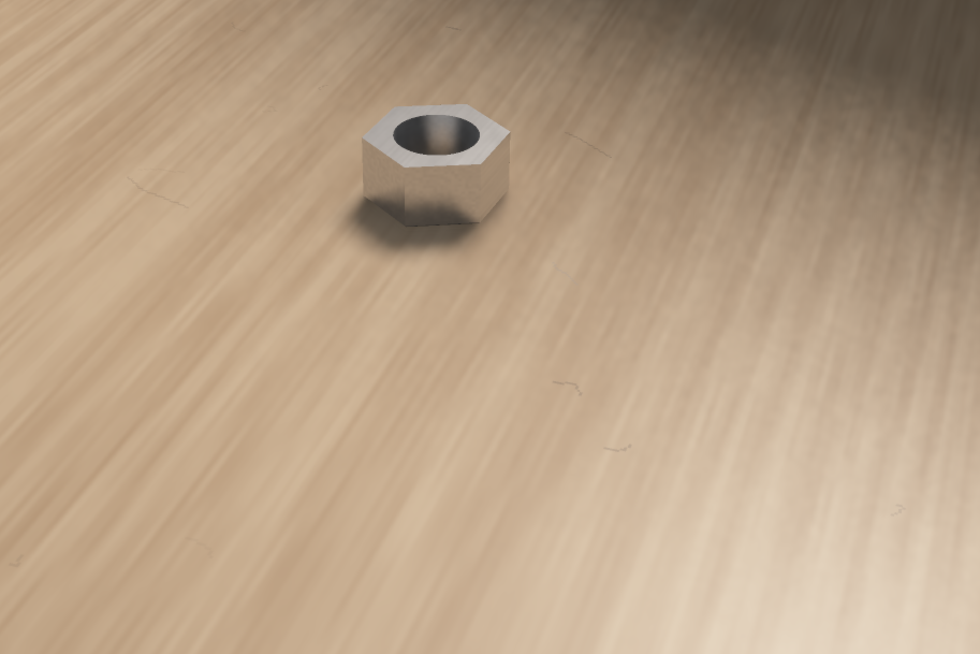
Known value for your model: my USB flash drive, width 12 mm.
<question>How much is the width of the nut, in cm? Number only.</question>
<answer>2.2</answer>
